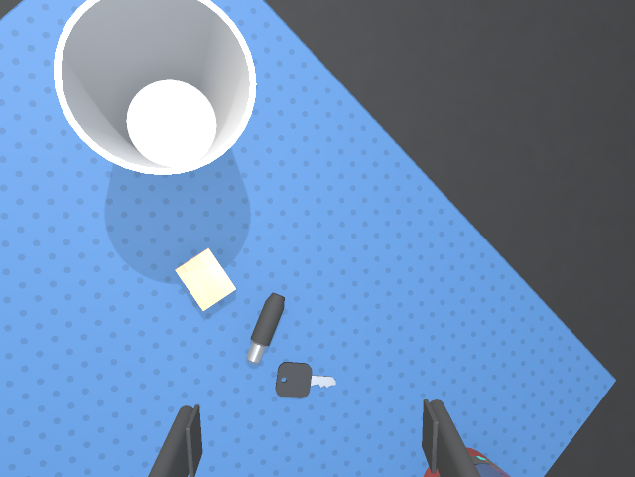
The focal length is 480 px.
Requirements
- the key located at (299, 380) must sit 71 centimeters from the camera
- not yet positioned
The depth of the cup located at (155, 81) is 30.9 centimeters.
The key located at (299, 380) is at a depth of 33.4 centimeters.
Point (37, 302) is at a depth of 29.8 centimeters.
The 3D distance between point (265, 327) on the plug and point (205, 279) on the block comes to 5 centimeters.
